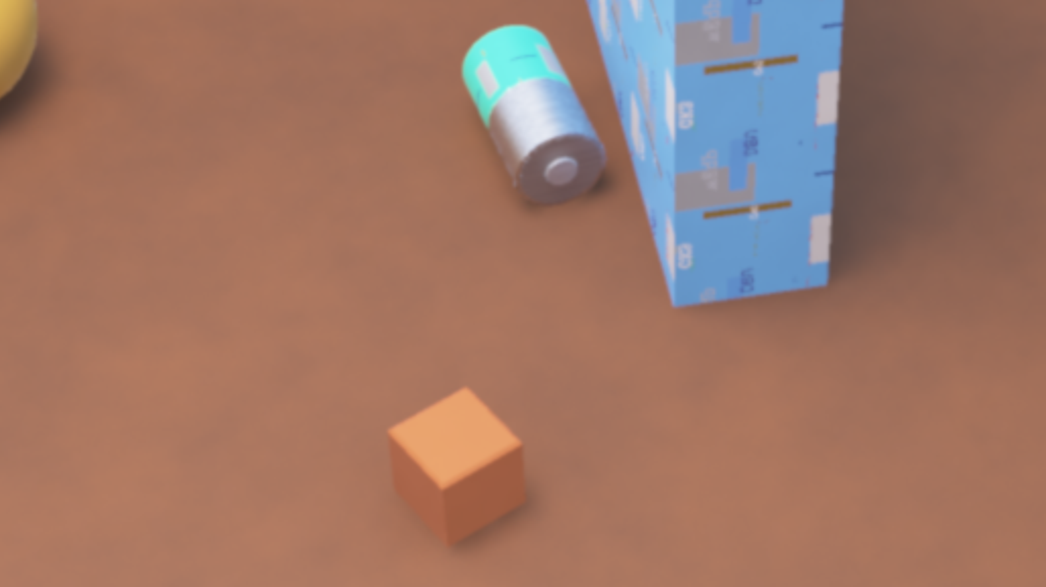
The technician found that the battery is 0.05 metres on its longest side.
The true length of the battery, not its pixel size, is 0.05 metres.
